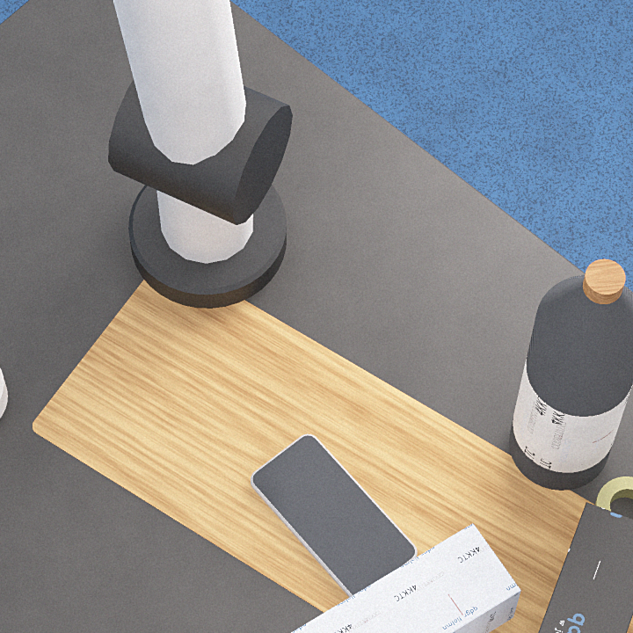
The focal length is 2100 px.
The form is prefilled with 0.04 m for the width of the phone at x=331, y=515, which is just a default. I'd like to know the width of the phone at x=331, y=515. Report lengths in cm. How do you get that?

Depth ~ 180.4 cm
Edge pixels: (301, 544), (363, 489)
Size in pixels = sqrt((363 - 301)**2 + (544 - 489)**2) = 83 px
Real size = depth * size in pixels / focal length = 180.4 * 83 / 2100 = 7.1 cm
